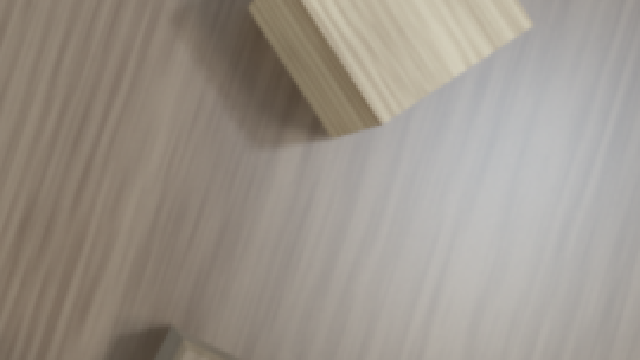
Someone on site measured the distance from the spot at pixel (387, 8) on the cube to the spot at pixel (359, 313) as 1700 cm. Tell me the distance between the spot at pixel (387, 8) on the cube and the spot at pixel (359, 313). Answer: It looks closer to 8 cm, so I'd double-check that 1700 cm.
